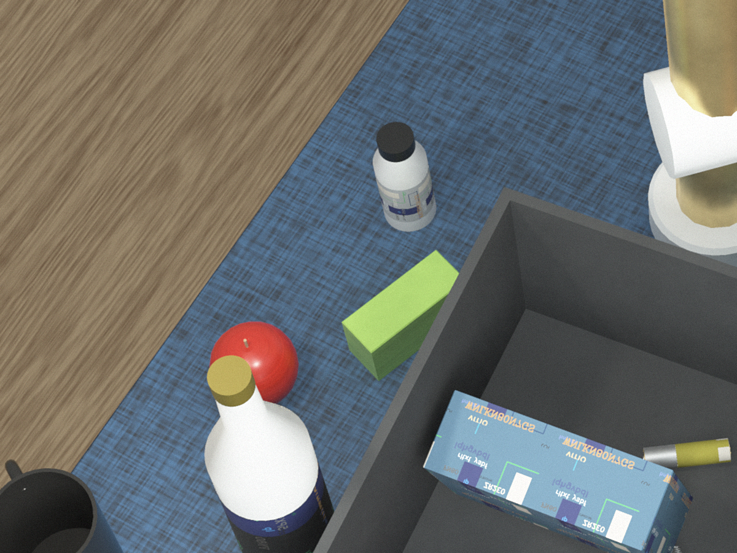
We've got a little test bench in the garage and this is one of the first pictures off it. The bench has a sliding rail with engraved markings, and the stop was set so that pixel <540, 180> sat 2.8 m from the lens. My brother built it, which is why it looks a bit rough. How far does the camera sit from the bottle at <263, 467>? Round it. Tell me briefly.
That's 2.3 m.
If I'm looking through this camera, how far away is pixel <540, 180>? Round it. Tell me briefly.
No need to estimate: it's 2.8 m.
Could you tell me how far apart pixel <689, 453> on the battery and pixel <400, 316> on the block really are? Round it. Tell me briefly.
0.3 m
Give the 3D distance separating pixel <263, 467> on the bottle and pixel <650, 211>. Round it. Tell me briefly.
I get 0.6 m.
